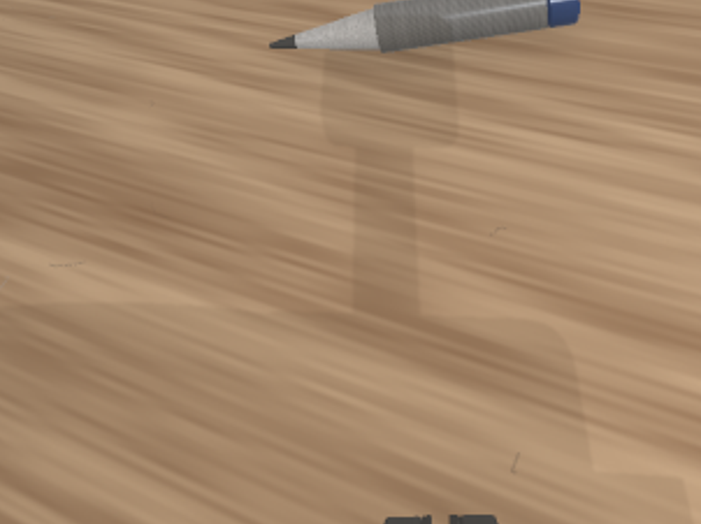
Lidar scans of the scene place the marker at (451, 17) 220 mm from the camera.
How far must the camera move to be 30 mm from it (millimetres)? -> 190
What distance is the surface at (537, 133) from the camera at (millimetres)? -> 201
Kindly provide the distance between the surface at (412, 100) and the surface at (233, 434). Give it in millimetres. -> 118
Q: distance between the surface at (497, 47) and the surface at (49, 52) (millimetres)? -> 180
